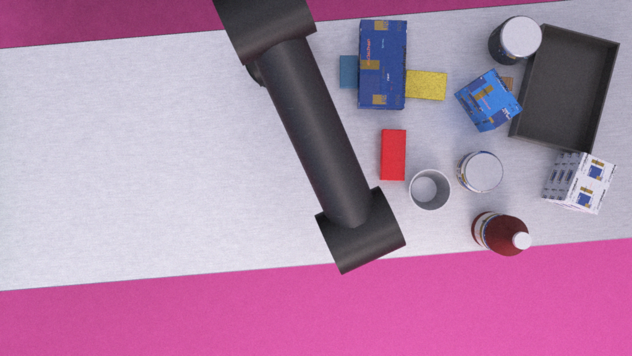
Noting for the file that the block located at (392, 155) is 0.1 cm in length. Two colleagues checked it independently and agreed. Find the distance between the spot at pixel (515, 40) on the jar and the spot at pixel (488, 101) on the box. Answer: 0.14 m
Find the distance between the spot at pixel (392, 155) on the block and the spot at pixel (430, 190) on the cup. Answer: 0.12 m
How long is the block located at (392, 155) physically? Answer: Roughly 0.1 m. The 0.1 cm figure must have the wrong number or unit.
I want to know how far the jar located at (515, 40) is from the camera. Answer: 1.71 m
